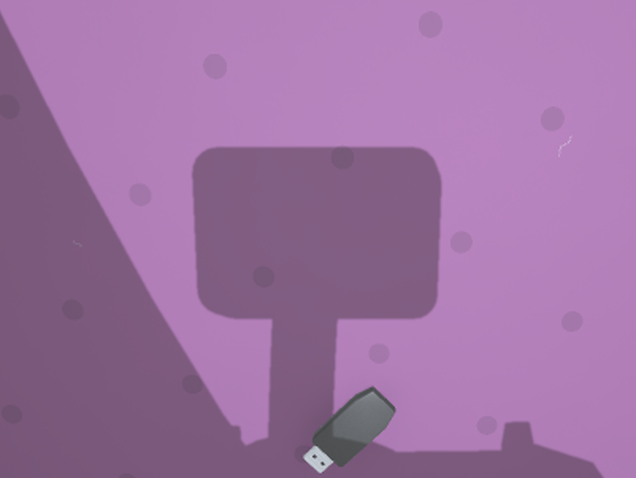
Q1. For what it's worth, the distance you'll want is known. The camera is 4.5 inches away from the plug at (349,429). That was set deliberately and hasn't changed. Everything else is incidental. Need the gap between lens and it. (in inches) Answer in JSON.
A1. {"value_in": 4.5}

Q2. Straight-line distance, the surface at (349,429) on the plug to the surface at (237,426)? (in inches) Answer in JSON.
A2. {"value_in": 1.1}

